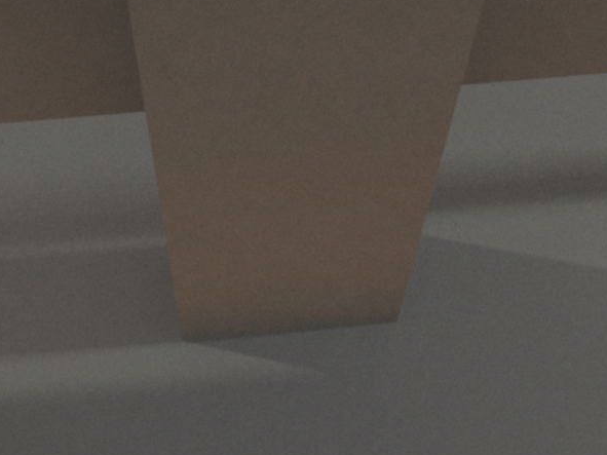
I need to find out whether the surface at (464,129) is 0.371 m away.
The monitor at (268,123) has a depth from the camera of 0.418 m.
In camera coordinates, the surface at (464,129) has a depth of 0.612 m.
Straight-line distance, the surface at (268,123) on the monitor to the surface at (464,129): 0.2 m.
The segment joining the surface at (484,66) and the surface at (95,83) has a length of 0.081 m.
